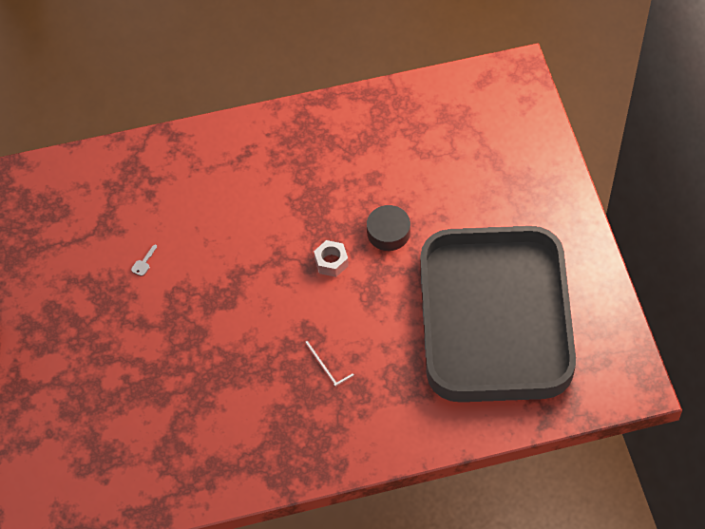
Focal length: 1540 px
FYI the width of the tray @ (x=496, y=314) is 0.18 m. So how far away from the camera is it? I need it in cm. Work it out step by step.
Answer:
Real span ≈ 18.0 cm (your figure)
Edges: (423, 318), (570, 309)
Span in the image = √((570 − 423)² + (318 − 309)²) = 147 px
Depth = focal length × real span / span in the image = 1540 × 18.0 / 147 = 188.6 cm
